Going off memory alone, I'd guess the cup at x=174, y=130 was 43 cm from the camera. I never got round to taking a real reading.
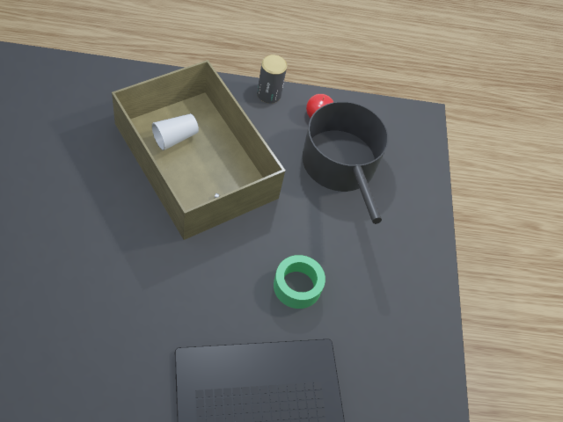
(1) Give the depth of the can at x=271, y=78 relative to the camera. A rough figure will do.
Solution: 181 cm
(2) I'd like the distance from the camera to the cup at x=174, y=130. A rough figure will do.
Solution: 172 cm
